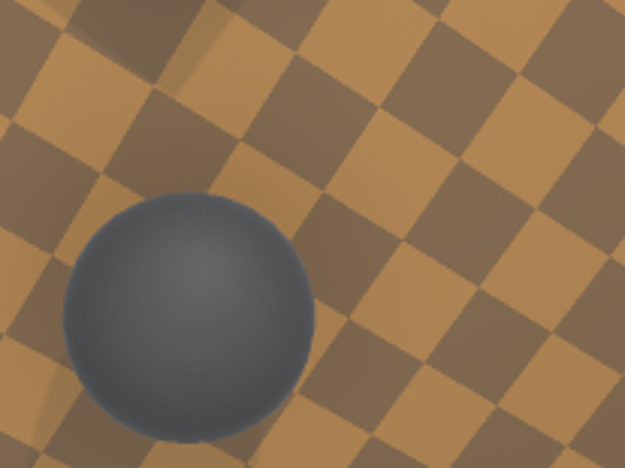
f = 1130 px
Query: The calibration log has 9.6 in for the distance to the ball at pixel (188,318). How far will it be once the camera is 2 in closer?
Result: 7.6 in
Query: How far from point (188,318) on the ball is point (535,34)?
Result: 4.8 in
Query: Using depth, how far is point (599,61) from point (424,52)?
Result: 1.8 in
